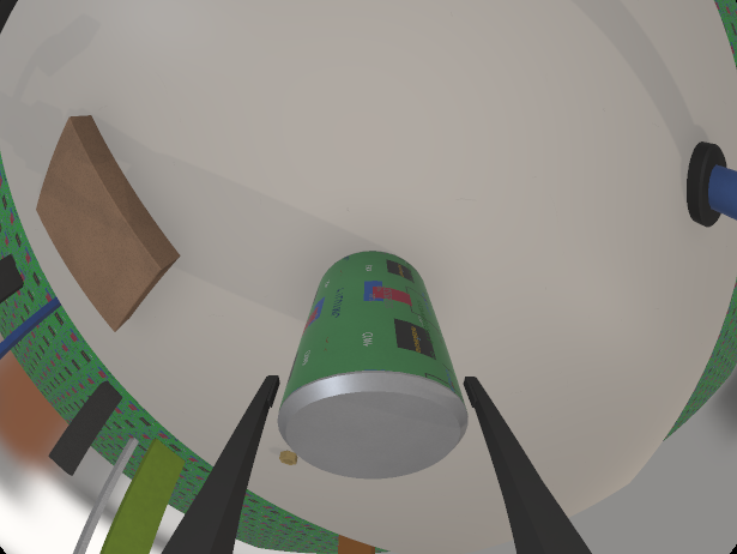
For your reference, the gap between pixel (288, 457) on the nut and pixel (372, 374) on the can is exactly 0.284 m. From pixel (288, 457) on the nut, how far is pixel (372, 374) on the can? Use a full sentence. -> The Euclidean distance from pixel (288, 457) on the nut to pixel (372, 374) on the can measures 0.284 m.
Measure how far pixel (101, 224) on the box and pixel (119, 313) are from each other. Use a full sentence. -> The straight-line distance between pixel (101, 224) on the box and pixel (119, 313) is 0.078 m.
